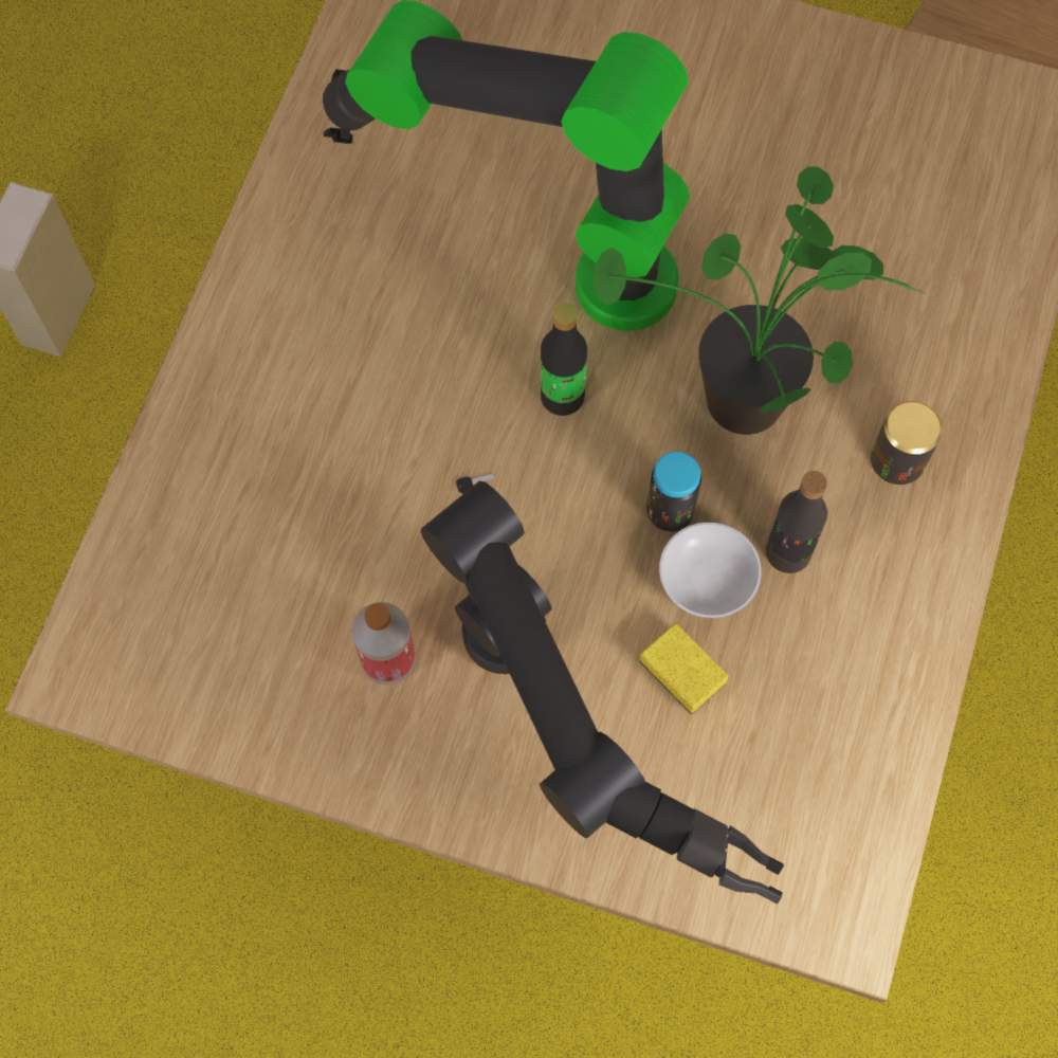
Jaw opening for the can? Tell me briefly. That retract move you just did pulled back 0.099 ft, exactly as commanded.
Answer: Maybe 0.2 ft.
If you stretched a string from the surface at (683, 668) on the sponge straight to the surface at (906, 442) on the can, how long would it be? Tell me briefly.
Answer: Around 1.3 ft, point to point.
